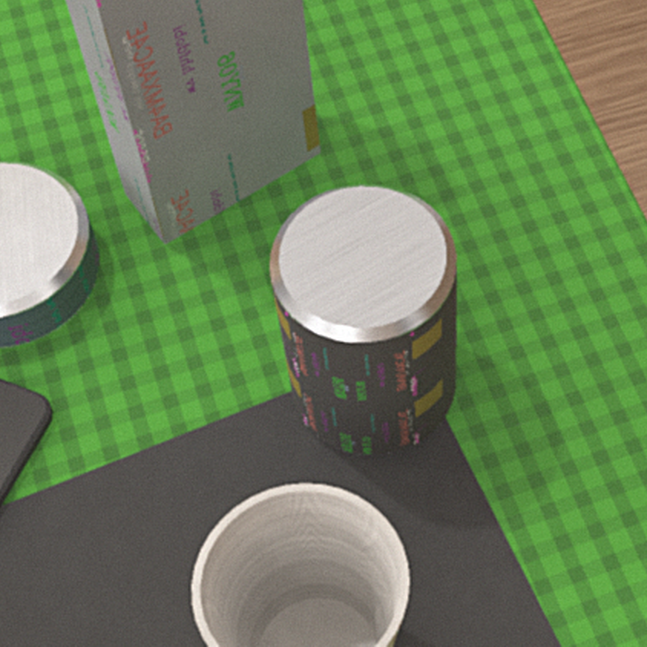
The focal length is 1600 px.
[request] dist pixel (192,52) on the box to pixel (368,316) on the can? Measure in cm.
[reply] Around 14.6 cm
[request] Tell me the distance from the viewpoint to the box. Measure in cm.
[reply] Around 67.4 cm
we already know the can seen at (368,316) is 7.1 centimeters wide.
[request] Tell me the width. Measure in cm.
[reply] 7.1 cm
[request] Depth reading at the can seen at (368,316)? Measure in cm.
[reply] Around 61.6 cm
